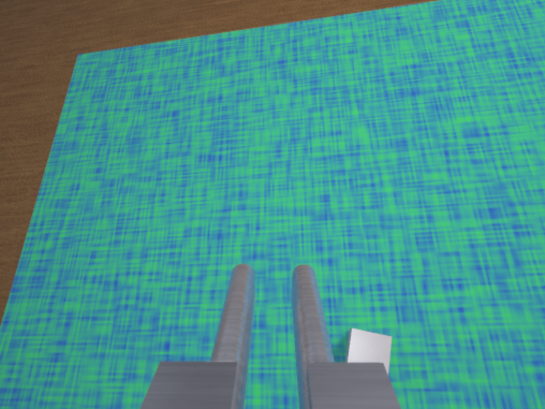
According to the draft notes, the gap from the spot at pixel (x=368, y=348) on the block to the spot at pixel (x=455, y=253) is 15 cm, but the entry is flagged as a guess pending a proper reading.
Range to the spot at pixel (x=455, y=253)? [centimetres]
36.9 cm.
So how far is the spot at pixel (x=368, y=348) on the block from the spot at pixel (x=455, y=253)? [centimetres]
16.3 cm.
